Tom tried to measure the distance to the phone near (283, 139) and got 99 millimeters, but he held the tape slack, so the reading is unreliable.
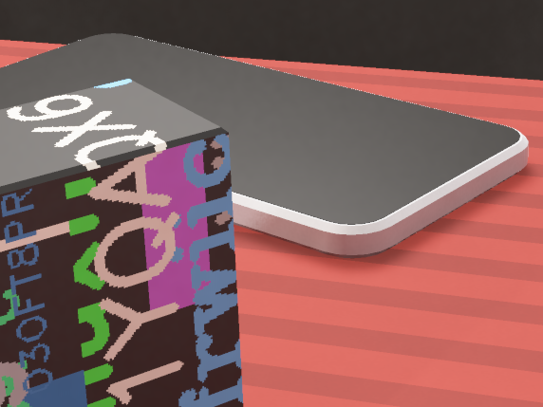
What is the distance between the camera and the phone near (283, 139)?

389 millimeters

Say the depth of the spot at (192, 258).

234 millimeters

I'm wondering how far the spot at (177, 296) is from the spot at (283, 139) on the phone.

158 millimeters

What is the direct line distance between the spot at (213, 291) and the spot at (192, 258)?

7 millimeters

